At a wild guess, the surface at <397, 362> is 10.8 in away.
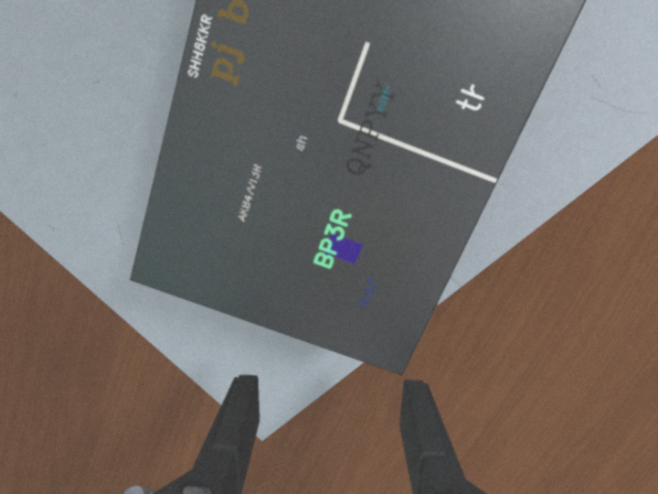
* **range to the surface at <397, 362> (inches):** 5.3
